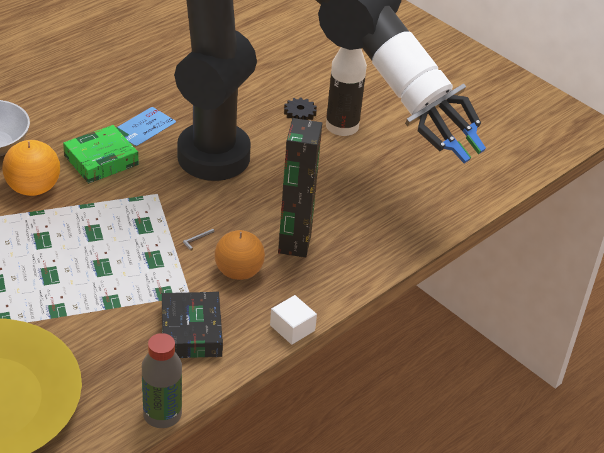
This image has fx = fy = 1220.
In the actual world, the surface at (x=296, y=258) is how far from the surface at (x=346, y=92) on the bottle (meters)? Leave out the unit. 0.3
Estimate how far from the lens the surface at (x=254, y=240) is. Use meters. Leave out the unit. 1.6
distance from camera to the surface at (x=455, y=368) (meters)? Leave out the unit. 2.36
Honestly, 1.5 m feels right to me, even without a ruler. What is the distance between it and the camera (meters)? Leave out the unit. 2.36
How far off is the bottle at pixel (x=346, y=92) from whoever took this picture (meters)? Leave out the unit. 1.82
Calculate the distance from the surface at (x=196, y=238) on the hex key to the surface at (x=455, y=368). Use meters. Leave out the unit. 0.85
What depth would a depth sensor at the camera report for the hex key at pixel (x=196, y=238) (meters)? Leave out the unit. 1.68
